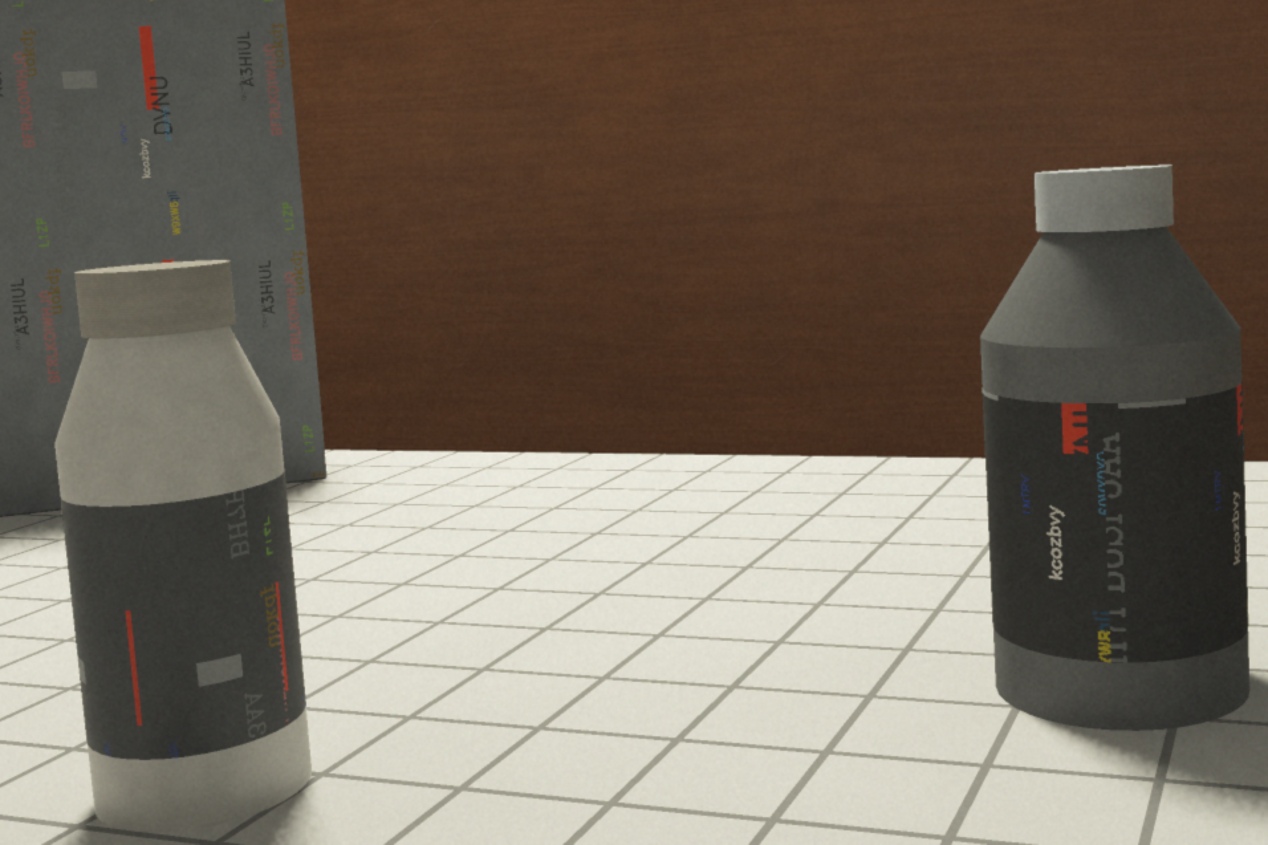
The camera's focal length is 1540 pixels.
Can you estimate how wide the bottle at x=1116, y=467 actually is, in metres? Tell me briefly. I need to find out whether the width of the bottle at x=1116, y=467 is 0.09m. The physical width of the bottle at x=1116, y=467 comes out to 0.05m.
